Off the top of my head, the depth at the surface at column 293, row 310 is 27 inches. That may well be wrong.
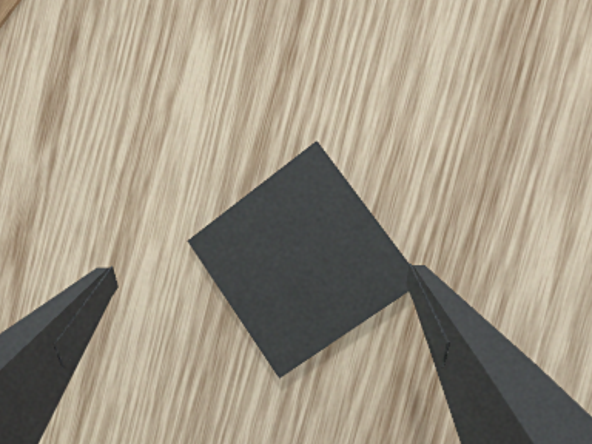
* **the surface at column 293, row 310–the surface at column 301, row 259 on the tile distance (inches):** 1
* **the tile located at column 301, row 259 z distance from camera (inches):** 7
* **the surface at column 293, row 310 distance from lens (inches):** 7
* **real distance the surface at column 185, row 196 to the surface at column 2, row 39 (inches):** 5
